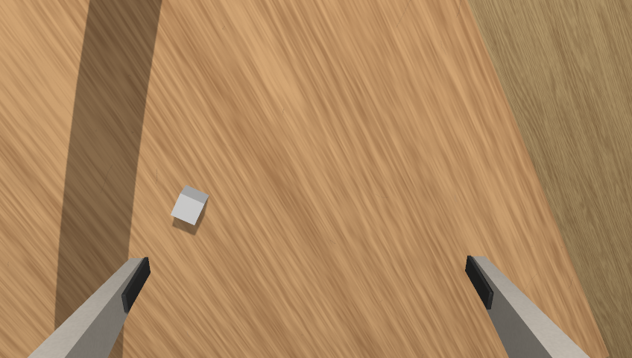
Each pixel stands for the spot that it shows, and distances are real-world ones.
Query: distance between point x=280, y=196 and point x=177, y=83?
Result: Around 14.8 centimetres
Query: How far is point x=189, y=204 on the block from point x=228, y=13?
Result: Around 18.1 centimetres
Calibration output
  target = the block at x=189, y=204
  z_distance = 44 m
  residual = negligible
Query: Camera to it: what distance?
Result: 44 m can't be right. It looks like about 43.7 centimetres.
